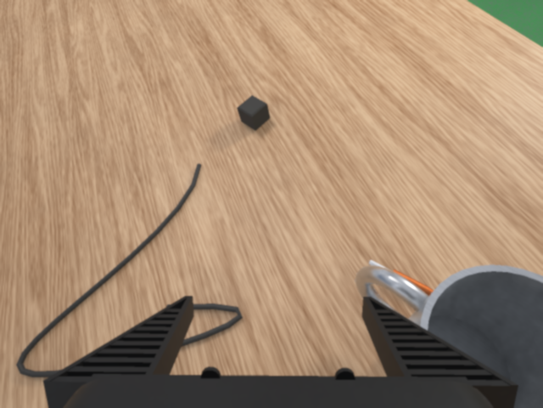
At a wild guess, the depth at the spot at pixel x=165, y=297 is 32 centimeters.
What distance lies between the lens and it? 26.7 centimeters.
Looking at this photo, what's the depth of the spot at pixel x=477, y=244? 24.9 centimeters.
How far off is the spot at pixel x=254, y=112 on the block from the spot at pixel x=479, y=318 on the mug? 24.9 centimeters.
